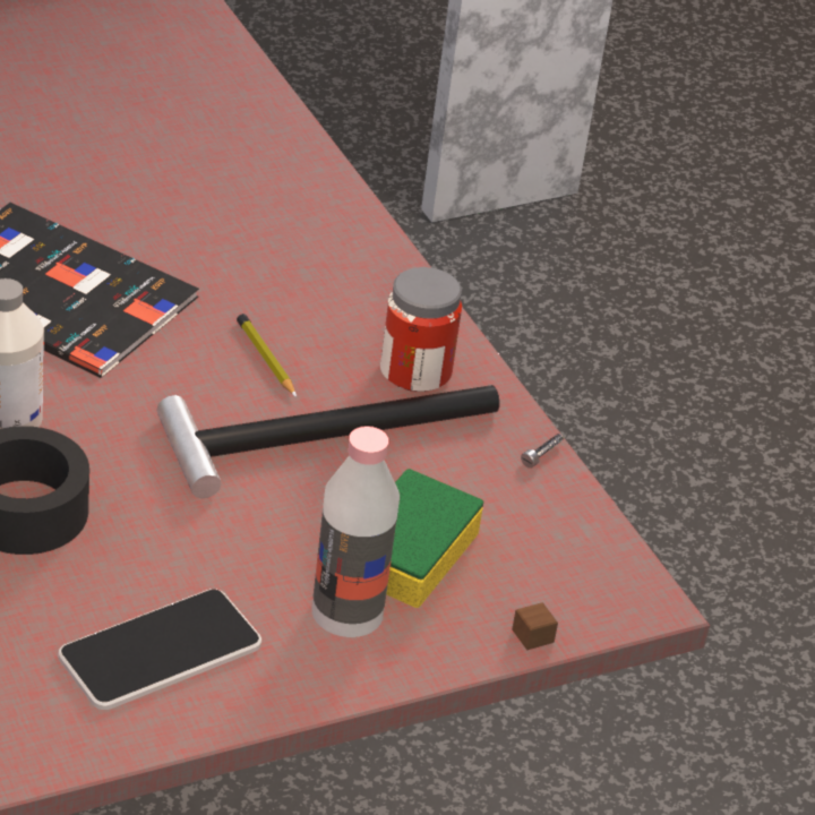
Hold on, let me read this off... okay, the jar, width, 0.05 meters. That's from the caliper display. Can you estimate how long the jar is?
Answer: The overall length of the jar works out to 0.09 meters.
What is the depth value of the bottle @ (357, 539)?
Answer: The z-distance from the camera to the bottle @ (357, 539) is 1.45 meters.
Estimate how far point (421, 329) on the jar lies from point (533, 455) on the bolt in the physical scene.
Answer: Between point (533, 455) on the bolt and point (421, 329) on the jar, the distance is 0.11 meters.
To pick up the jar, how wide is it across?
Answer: The jar has a width of 0.05 meters.
